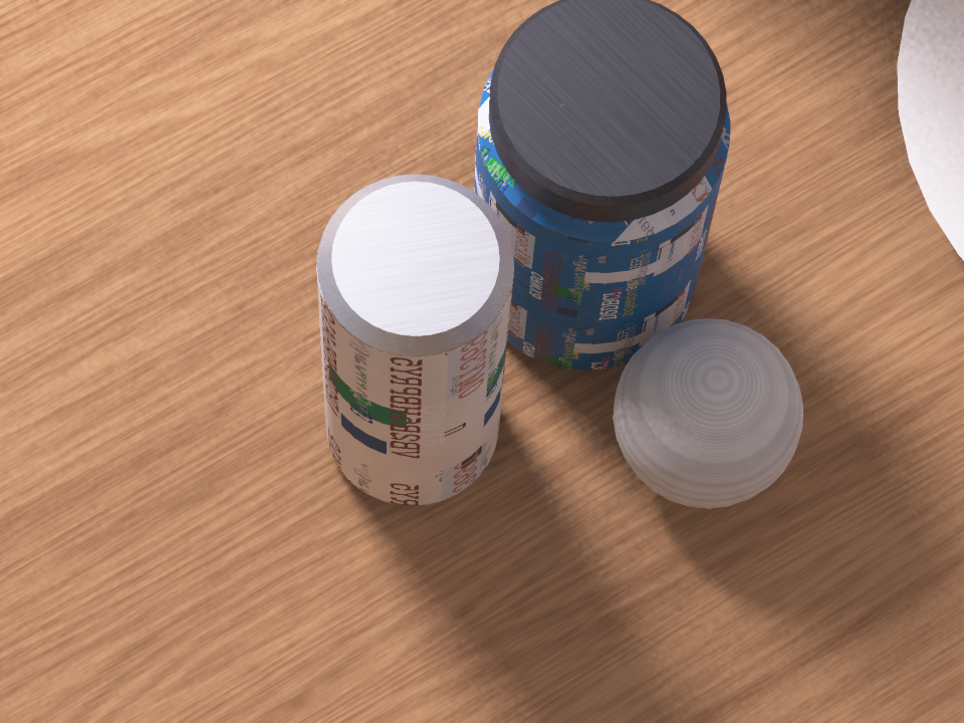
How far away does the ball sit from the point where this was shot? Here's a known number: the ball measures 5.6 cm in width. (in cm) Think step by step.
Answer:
Real span = 5.6 cm (your figure)
Edge pixels: (614, 413), (802, 413)
Span in the image = 802 - 614 = 188 px
Focal length ≈ 3100 px
Depth = focal length × real span / span in the image = 3100 × 5.6 / 188 = 92.3 cm
